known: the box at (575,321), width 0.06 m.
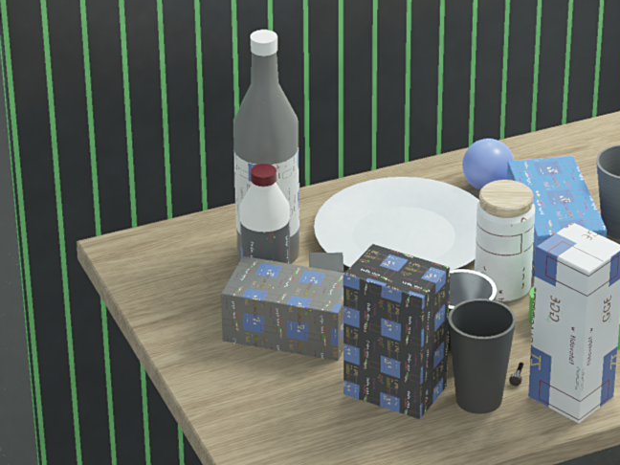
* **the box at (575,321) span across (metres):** 0.06
